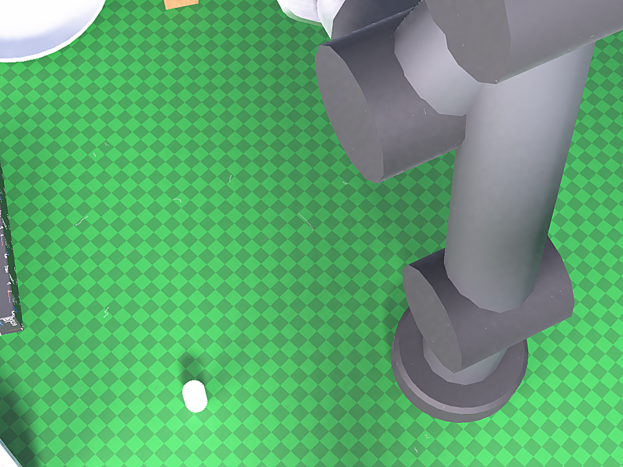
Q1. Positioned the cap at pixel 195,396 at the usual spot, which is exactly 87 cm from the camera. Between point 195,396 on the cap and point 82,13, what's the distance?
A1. 40.8 cm.

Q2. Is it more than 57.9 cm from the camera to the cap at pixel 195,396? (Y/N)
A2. Y.

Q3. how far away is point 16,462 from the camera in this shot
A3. 82.7 cm.

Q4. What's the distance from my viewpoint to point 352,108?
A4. 60.3 cm.

